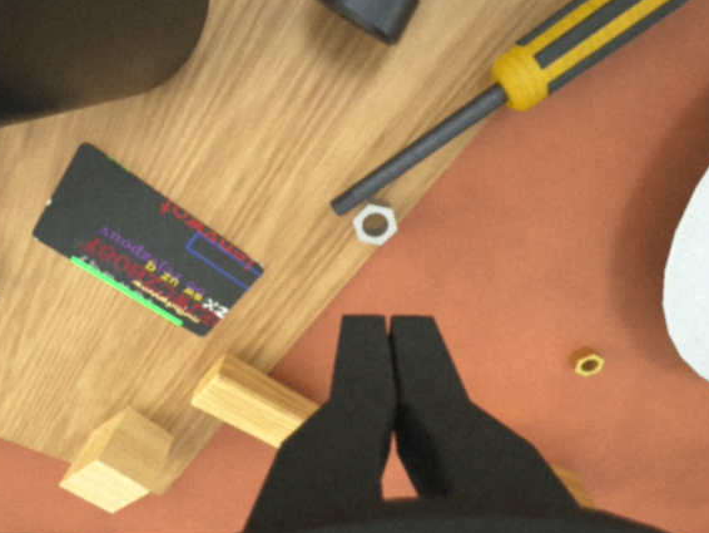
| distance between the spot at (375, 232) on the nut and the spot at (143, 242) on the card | 100 mm |
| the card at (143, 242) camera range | 165 mm |
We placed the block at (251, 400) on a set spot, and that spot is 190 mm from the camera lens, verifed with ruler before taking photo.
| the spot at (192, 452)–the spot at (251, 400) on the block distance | 82 mm |
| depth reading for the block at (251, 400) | 190 mm |
